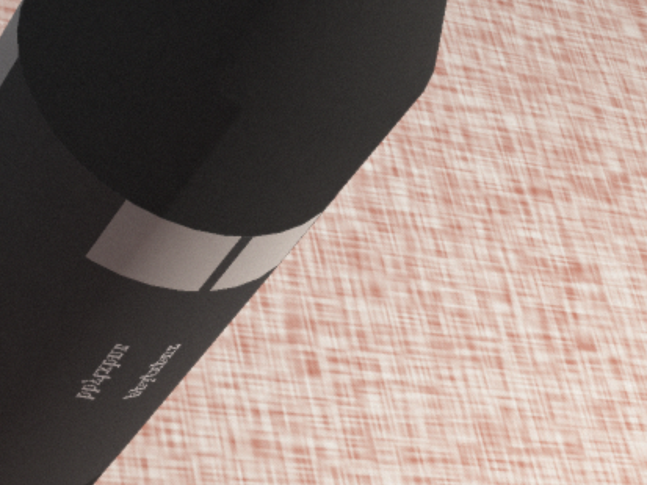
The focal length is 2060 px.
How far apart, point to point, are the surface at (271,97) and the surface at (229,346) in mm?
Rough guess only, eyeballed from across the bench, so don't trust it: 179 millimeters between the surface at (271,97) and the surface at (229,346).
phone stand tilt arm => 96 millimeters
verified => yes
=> Estimated: 226 millimeters.
